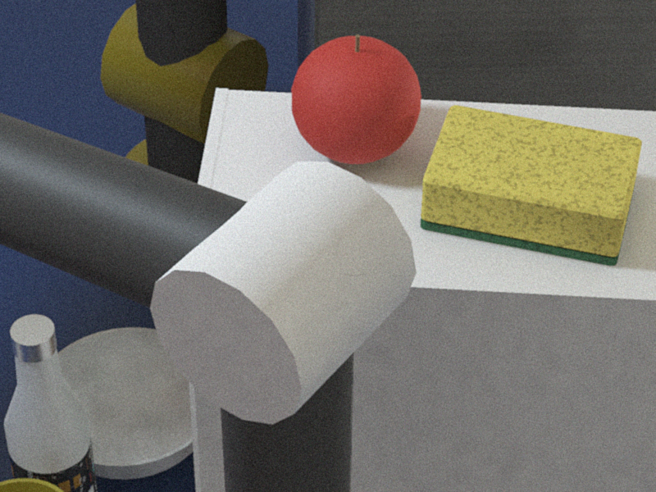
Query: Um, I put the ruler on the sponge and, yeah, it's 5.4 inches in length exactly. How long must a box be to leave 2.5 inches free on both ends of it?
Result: 10.4 inches
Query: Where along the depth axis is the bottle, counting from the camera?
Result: 57.7 inches
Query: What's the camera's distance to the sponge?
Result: 44 inches
